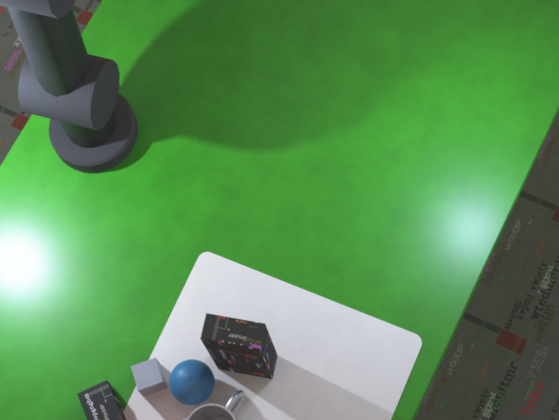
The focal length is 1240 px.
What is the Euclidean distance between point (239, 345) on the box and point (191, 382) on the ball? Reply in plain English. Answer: Approximately 0.14 m.
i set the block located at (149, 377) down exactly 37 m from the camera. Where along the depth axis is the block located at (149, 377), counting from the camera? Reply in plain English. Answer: 37 m can't be right. It looks like about 1.81 m.
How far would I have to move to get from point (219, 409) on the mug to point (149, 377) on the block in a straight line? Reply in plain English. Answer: Straight line: 0.12 m.
